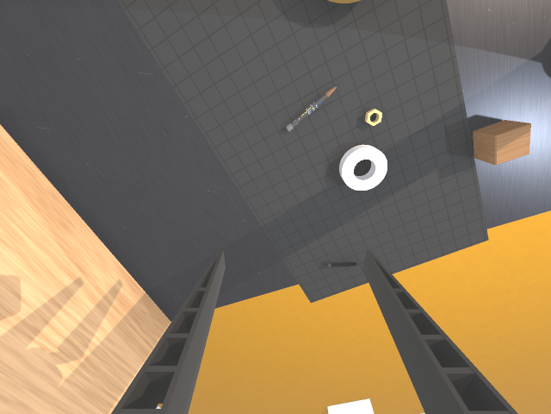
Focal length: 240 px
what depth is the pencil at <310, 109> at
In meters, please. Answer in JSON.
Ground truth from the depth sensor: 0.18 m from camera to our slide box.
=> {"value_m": 0.329}
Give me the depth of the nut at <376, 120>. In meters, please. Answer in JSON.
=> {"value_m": 0.335}
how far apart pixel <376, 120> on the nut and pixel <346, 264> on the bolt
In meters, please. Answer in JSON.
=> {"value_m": 0.253}
